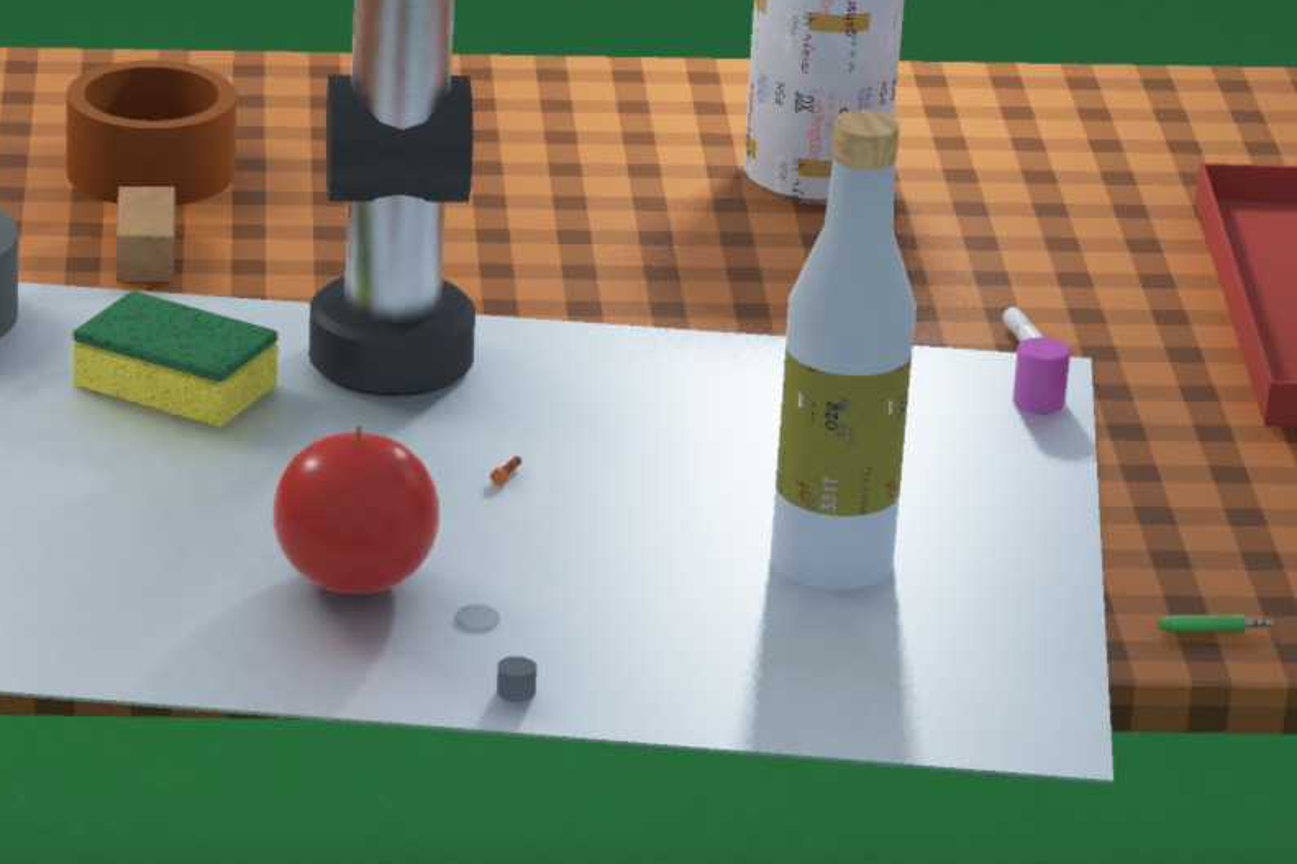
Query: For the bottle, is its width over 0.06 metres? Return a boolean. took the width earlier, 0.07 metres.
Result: True
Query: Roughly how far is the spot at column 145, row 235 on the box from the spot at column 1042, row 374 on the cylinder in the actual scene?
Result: 0.57 metres
